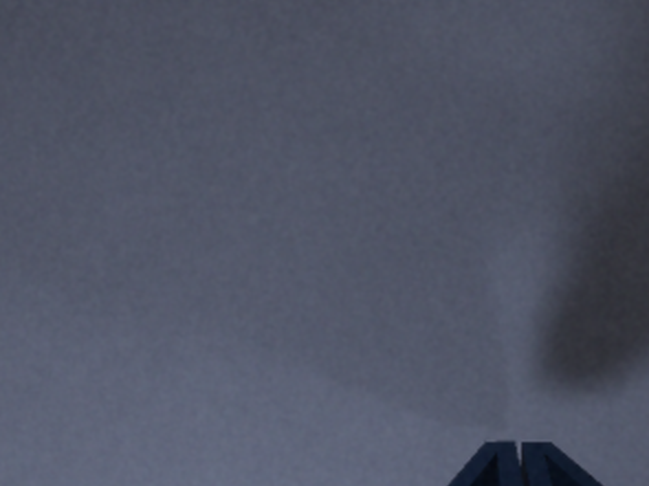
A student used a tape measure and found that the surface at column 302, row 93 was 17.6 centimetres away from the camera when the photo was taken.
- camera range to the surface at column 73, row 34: 18.3 centimetres.
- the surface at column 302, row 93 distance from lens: 17.6 centimetres.
